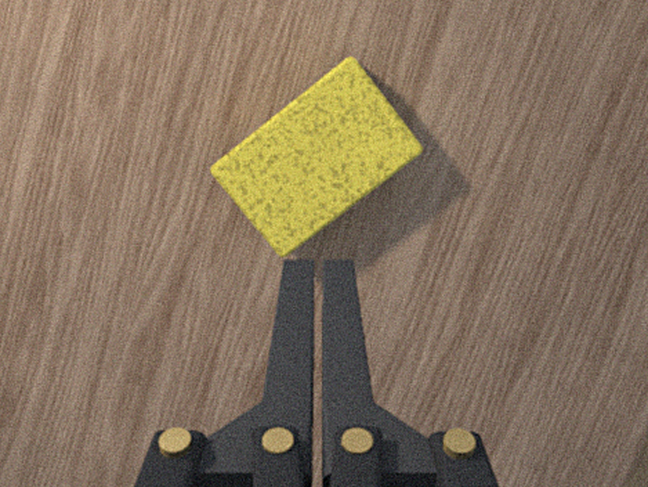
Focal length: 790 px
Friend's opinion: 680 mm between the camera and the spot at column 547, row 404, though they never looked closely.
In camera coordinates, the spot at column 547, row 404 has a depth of 526 mm.
